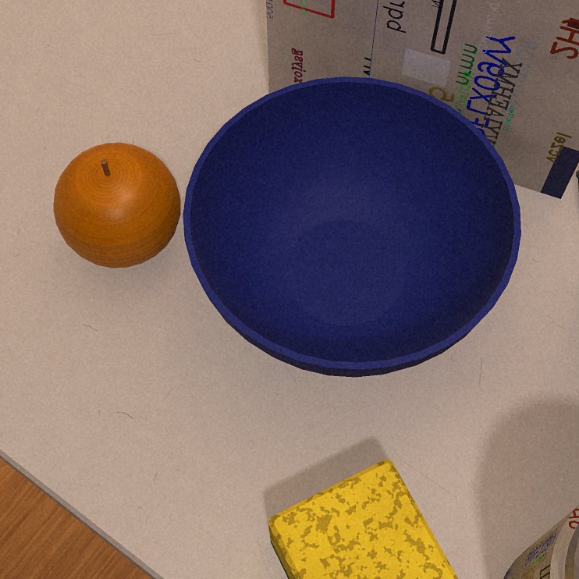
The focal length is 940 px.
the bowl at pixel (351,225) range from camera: 47 centimetres
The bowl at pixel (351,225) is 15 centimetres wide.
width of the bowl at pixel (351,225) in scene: 15 centimetres
